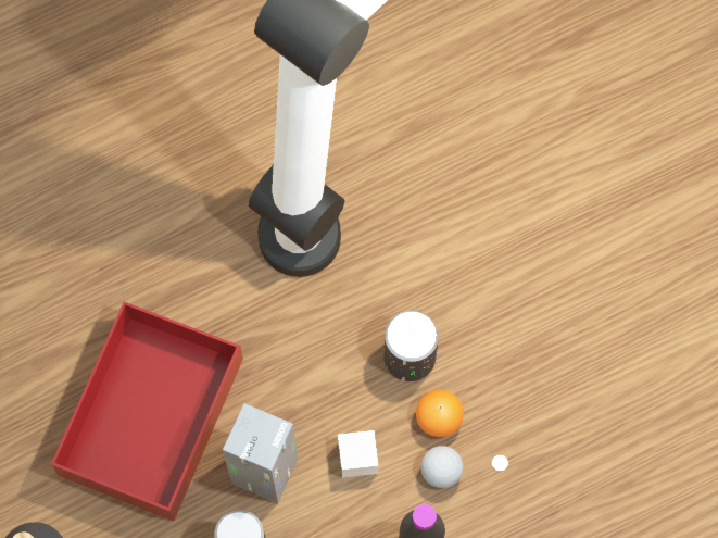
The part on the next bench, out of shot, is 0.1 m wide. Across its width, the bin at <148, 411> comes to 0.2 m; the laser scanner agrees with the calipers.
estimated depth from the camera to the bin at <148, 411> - 2.9 m
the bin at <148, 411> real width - 0.2 m
